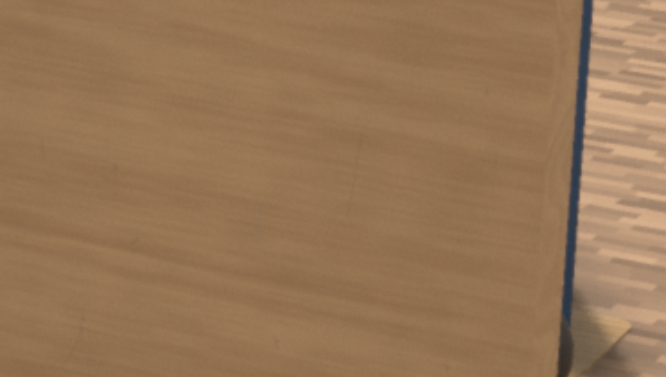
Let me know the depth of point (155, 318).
~89.6cm
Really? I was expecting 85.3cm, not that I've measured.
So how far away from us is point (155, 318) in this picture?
~89.6cm
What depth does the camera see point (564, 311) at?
~148.4cm
